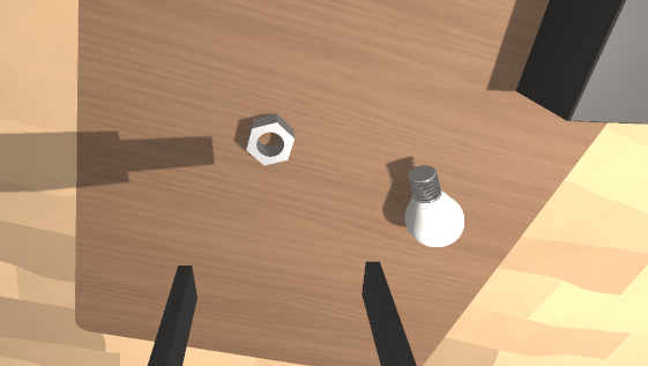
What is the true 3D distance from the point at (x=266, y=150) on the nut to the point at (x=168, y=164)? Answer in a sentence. The point at (x=266, y=150) on the nut and the point at (x=168, y=164) are 66 millimetres apart.
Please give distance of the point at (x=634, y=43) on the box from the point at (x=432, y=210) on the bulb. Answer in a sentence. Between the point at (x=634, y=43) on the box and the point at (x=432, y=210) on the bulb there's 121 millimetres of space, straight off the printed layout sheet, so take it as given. The direct distance between the point at (x=634, y=43) on the box and the point at (x=432, y=210) on the bulb works out to 121 millimetres.
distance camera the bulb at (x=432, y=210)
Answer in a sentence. In camera coordinates, the bulb at (x=432, y=210) has a depth of 238 millimetres.
